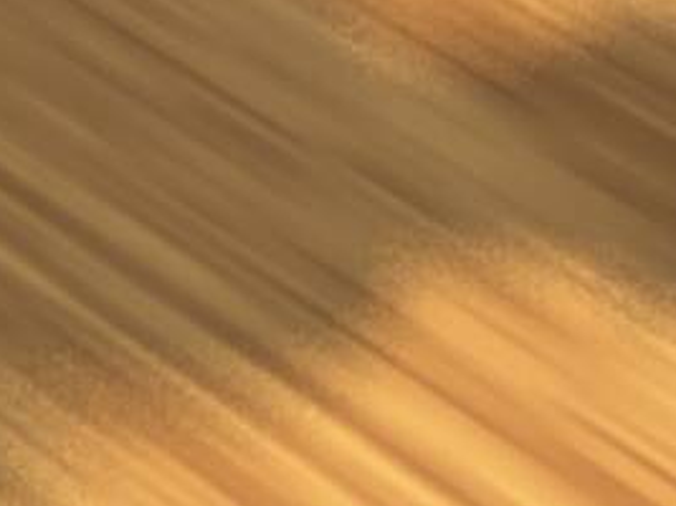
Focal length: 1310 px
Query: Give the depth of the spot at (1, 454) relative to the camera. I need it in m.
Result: 0.189
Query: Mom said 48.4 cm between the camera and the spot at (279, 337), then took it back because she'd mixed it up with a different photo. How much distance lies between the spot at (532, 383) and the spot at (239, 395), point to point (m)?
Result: 0.041
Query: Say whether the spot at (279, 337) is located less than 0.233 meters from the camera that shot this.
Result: Yes.
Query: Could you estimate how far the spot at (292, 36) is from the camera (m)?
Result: 0.194
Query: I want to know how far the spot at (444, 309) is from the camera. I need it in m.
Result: 0.183
